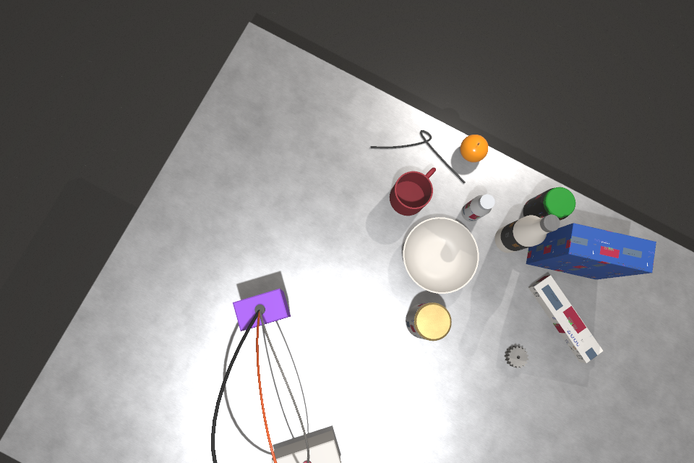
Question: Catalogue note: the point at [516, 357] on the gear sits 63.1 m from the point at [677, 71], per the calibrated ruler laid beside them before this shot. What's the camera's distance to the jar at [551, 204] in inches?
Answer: The camera is 44.6in from the jar at [551, 204].

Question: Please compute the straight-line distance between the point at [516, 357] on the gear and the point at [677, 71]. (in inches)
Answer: 63.1 m can't be right. It looks like about 63.1in.

